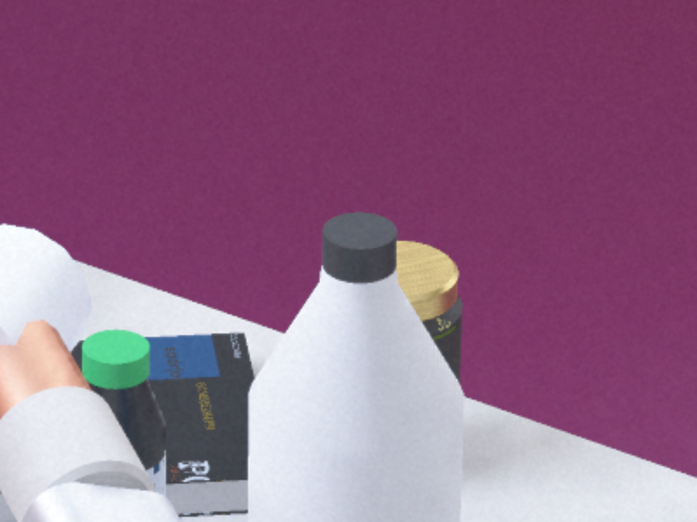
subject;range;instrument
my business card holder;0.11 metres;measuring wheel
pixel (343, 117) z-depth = 4.49 metres
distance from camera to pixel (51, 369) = 2.46 metres
